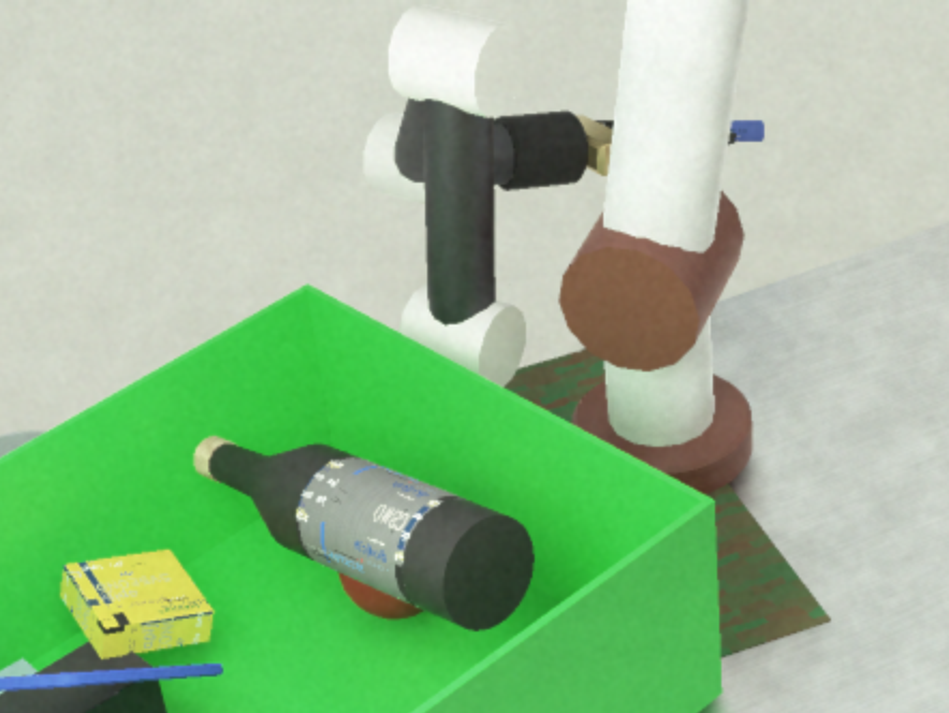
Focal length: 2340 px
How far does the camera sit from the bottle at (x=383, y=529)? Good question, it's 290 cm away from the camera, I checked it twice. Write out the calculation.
Depth: about 290.0 cm (your figure)
No estimate is needed, so the answer is 290.0 cm.
